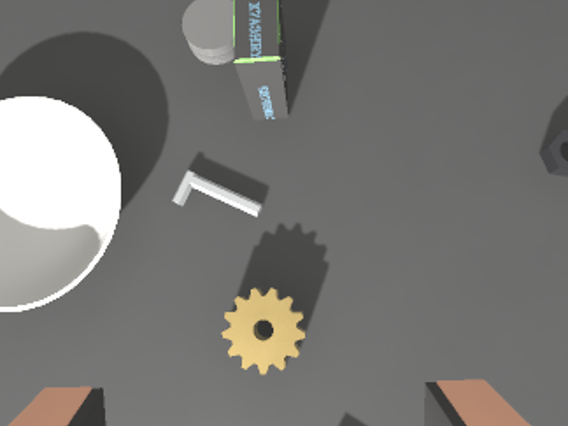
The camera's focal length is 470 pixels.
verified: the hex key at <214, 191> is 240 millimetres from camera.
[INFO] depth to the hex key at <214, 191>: 240 millimetres.
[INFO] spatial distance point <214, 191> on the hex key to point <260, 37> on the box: 84 millimetres.
